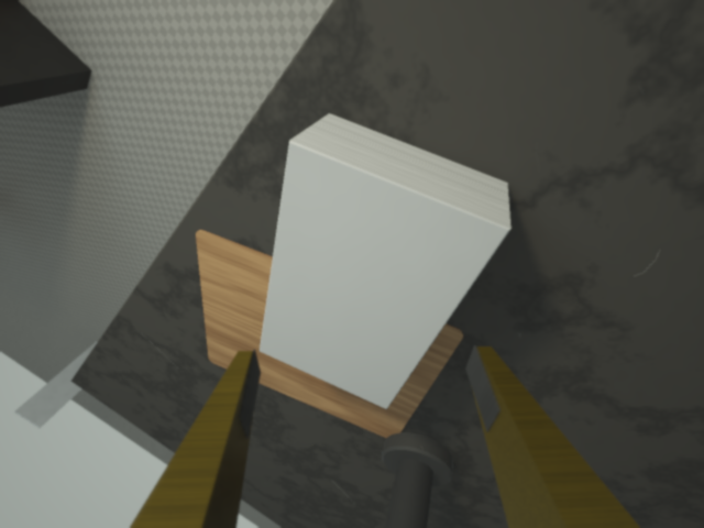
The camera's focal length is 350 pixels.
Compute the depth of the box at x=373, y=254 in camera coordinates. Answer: approximately 21.8 cm
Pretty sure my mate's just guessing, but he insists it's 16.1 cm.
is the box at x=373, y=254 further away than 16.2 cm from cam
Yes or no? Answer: yes
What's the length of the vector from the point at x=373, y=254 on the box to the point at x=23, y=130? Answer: approximately 209.9 cm
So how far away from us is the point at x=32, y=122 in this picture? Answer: approximately 153 cm
